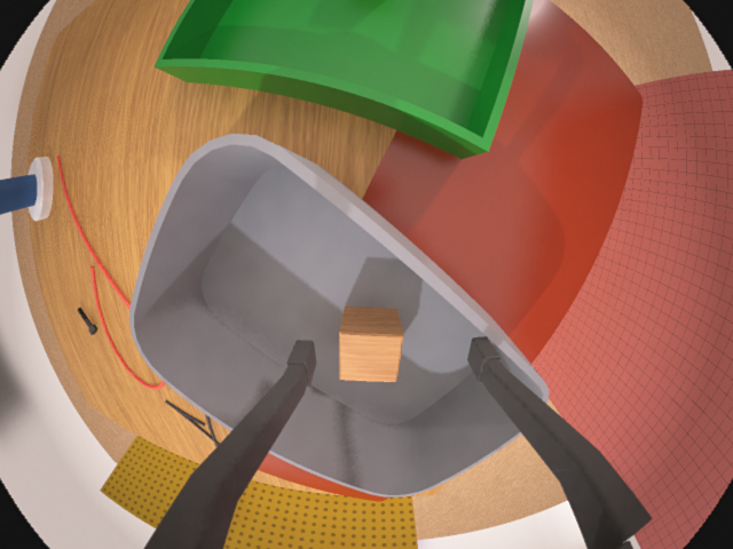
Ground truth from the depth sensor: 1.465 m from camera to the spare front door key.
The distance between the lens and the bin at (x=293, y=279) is 0.178 m.
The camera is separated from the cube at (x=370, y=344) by 0.15 m.
